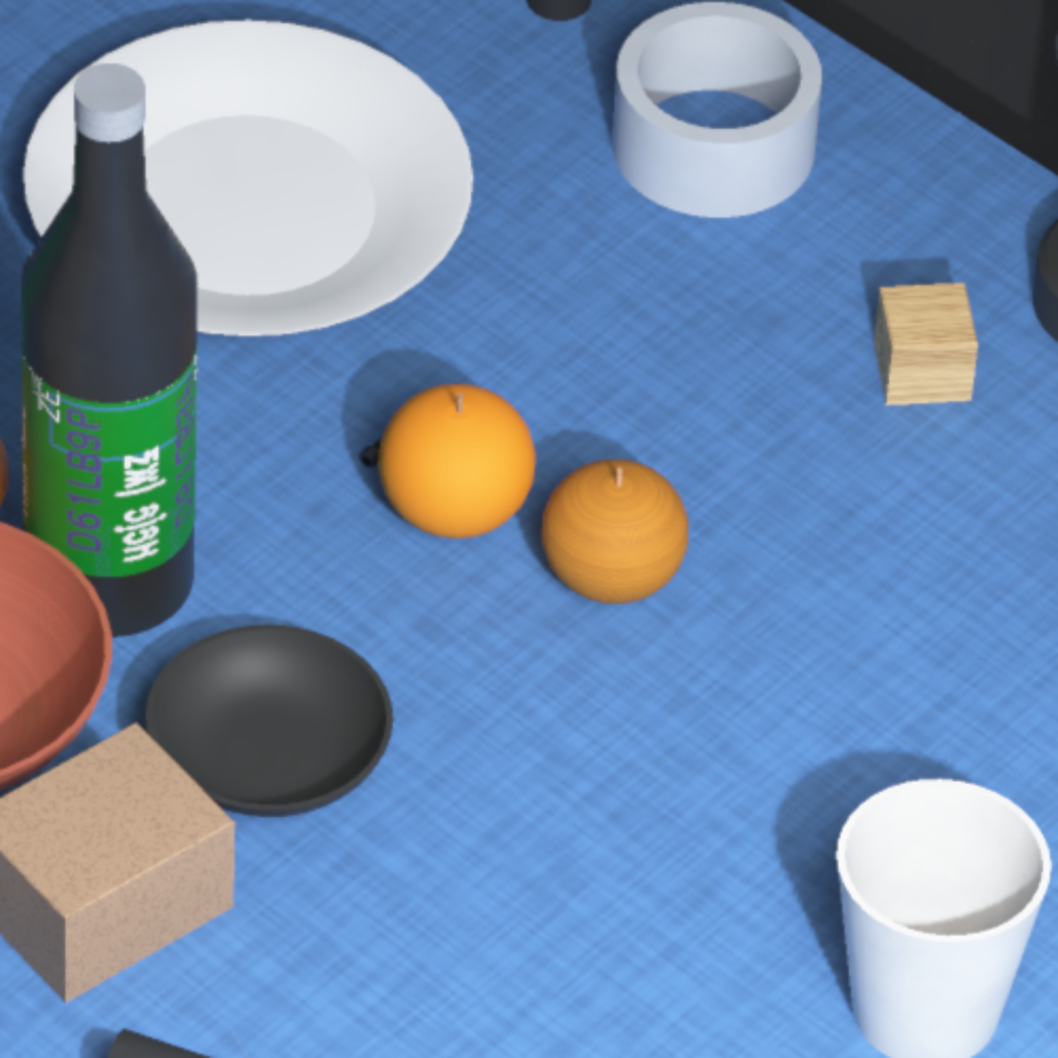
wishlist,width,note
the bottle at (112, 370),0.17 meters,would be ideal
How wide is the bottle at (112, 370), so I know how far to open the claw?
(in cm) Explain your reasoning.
Distance from the camera ≈ 331.1 cm
Edges: (22, 350), (195, 350)
Apparent span = 195 - 22 = 173 px
Focal length ≈ 7730 px
Real span = distance from the camera * apparent span / focal length = 331.1 * 173 / 7730 = 7.4 cm
